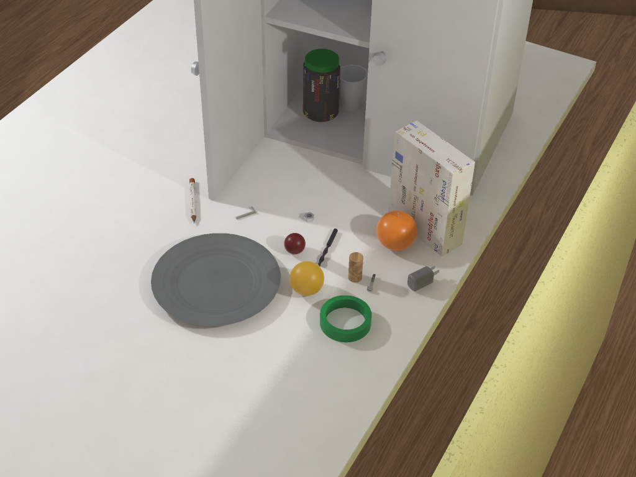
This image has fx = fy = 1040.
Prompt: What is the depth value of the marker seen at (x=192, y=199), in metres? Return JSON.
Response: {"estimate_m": 2.17}

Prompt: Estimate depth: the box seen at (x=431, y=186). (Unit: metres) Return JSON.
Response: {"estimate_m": 2}

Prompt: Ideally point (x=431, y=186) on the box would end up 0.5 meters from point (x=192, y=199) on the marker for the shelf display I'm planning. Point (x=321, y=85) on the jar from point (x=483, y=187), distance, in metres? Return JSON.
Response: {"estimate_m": 0.42}

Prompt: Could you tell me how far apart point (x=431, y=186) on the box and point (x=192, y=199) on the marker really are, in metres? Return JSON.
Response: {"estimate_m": 0.51}

